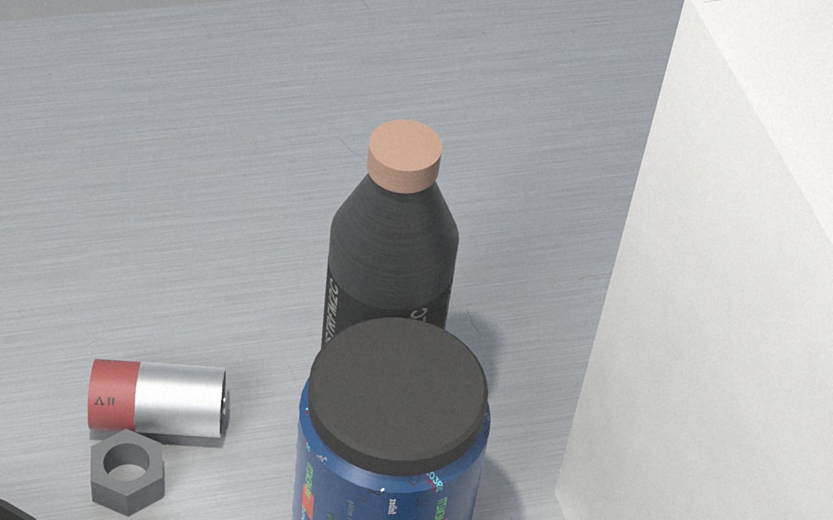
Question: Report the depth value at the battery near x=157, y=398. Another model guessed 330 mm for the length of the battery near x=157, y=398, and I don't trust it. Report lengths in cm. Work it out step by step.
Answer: True span ~ 6.3 cm
Opposite edges: (88, 393), (225, 402)
Span in pixels = sqrt((225 - 88)**2 + (402 - 393)**2) = 137 px
Focal length ~ 1740 px
Depth = focal length * true span / span in pixels = 1740 * 6.3 / 137 = 80.0 cm
